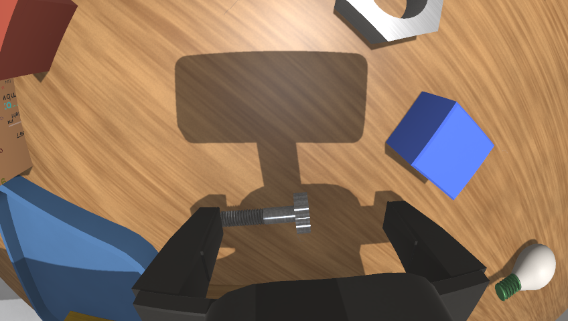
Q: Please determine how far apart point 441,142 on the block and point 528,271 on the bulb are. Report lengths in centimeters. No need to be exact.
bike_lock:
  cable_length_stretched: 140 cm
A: It's about 16 cm.
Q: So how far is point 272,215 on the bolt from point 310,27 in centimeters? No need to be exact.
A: My estimate is 8 cm.
